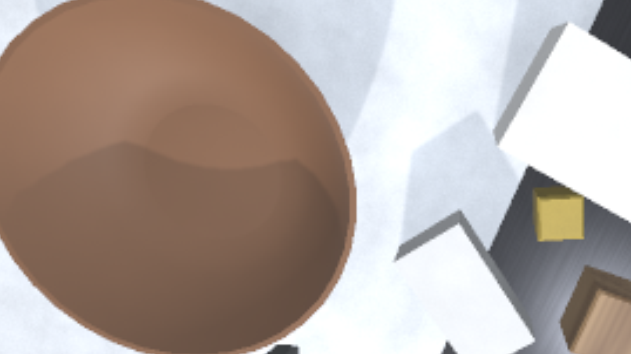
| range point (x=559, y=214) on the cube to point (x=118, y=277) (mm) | 215 |
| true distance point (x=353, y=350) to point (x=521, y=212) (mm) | 121 |
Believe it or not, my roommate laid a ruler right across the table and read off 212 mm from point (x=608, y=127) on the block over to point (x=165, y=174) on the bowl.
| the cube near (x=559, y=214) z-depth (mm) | 241 |
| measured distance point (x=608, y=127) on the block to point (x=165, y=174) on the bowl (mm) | 212 |
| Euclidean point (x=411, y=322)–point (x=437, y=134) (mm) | 102 |
